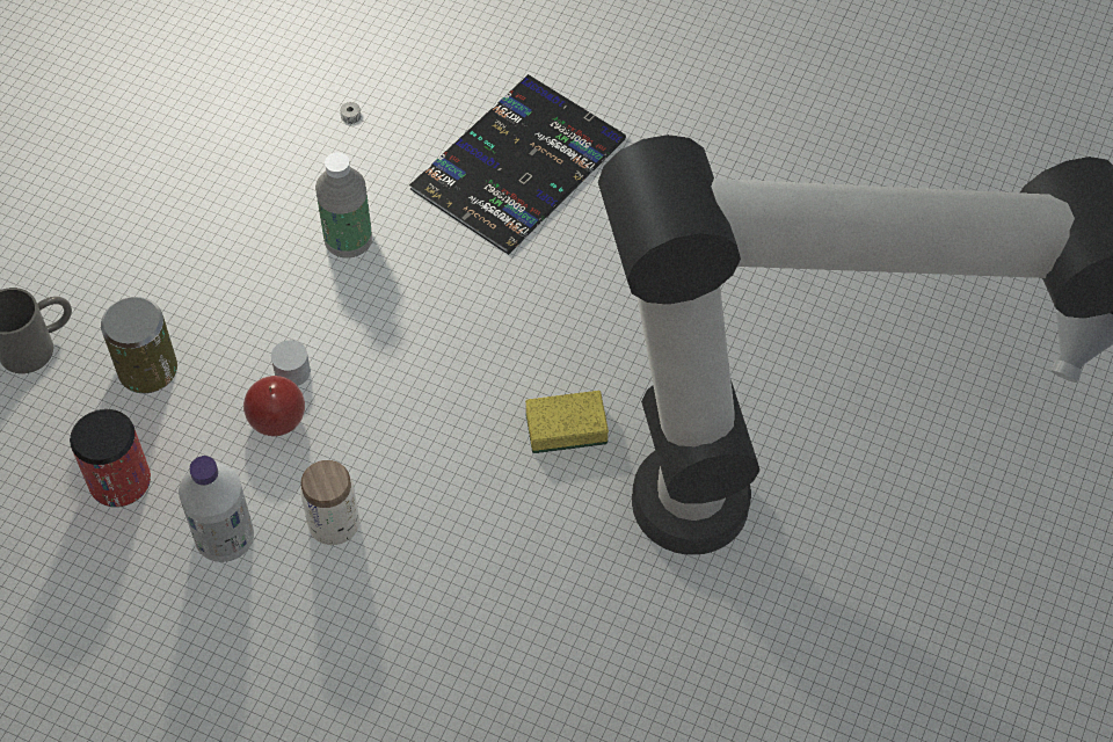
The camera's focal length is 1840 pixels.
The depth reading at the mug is 222 cm.
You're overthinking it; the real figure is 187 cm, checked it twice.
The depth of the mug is 187 cm.
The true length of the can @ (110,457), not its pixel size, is 10 cm.
